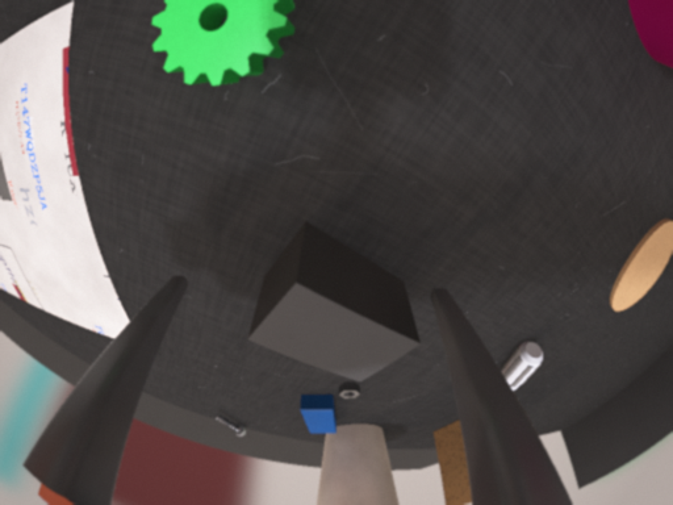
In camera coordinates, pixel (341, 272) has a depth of 9 centimeters.
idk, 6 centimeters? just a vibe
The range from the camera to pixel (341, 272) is 9 centimeters.
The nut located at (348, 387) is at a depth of 17 centimeters.
